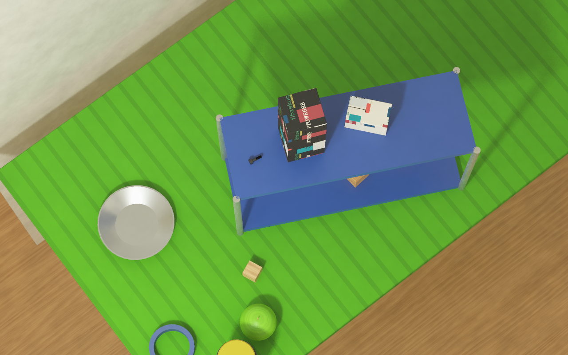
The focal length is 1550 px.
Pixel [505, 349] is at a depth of 4.23 m.
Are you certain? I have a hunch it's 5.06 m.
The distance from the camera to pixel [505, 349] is 4.23 m.
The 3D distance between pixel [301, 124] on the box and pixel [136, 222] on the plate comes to 0.6 m.
